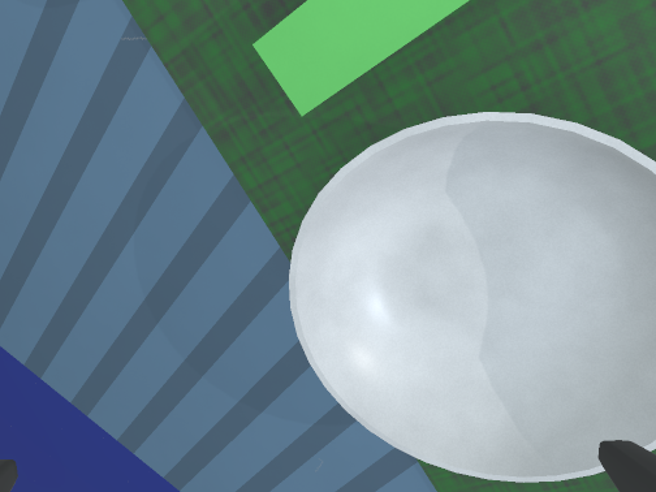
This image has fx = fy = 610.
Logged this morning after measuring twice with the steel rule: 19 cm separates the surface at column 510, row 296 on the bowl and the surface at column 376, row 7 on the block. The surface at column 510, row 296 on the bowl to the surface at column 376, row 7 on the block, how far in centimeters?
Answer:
19
